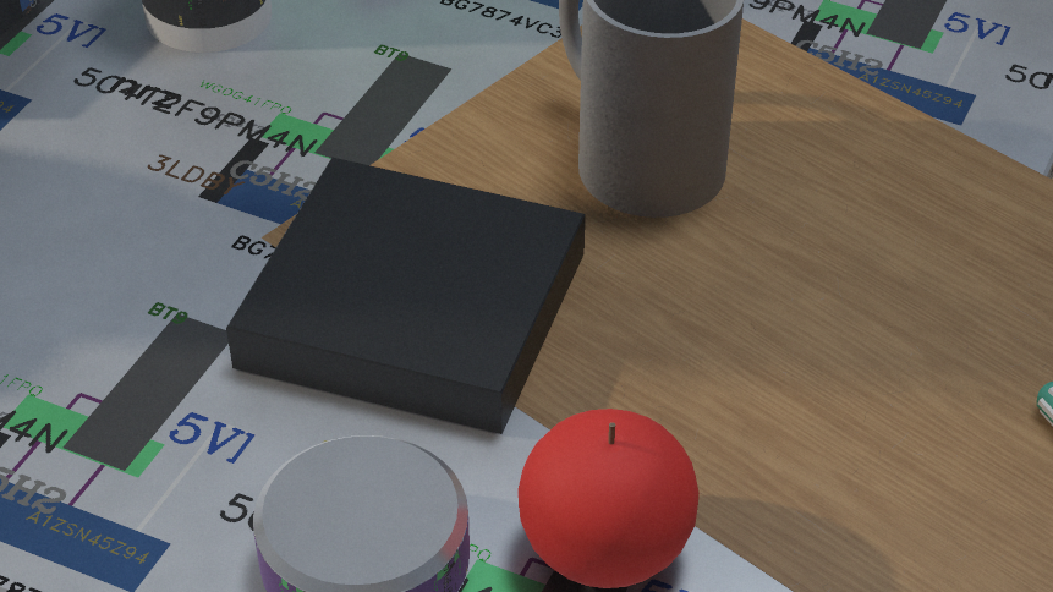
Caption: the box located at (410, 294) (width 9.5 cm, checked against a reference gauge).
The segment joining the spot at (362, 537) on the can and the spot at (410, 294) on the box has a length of 10.7 cm.
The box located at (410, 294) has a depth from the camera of 61.3 cm.
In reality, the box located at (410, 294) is 9.5 cm wide.
